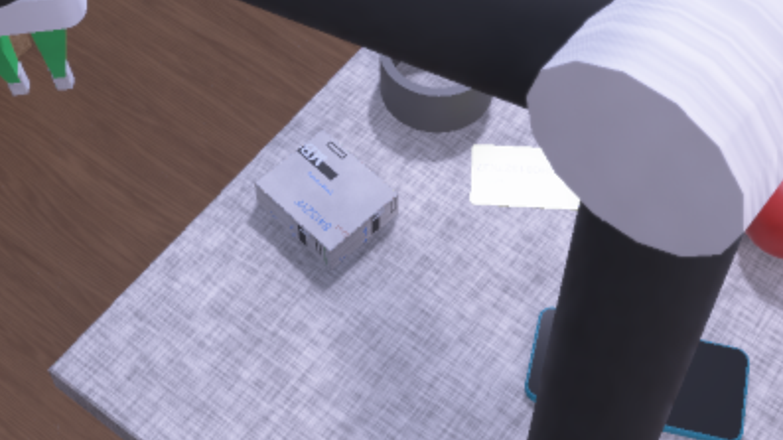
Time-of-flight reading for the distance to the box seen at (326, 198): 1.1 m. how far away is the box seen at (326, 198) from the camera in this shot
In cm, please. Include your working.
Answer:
Distance = 110.0 cm (given)
Answer: 110.0 cm
